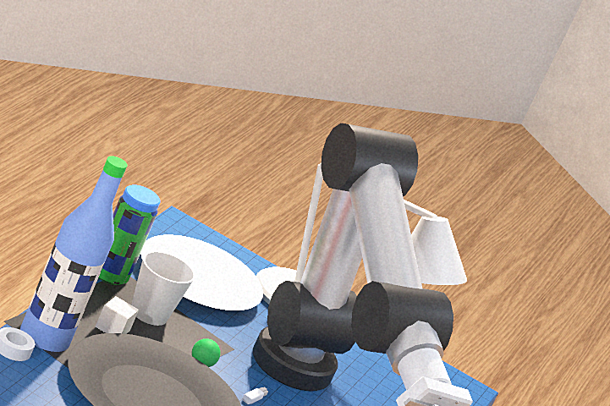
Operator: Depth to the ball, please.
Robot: 3.61 meters
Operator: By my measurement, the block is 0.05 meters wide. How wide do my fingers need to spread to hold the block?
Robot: 0.05 meters
